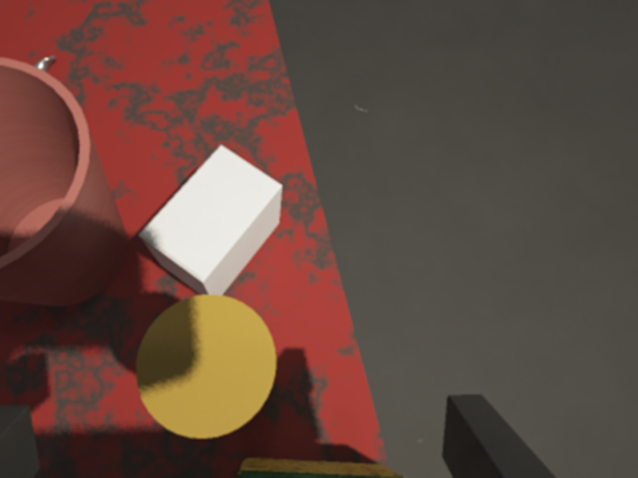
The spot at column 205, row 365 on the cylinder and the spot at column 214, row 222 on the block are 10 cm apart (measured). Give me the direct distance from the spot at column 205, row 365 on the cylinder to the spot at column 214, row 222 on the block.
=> 10 cm
